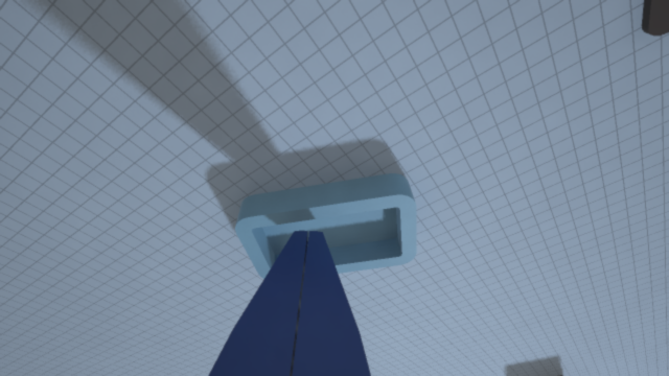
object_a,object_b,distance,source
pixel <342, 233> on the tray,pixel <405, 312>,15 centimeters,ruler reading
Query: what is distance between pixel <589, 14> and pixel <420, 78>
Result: 8.5 centimeters
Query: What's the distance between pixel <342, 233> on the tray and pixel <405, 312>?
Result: 15 centimeters
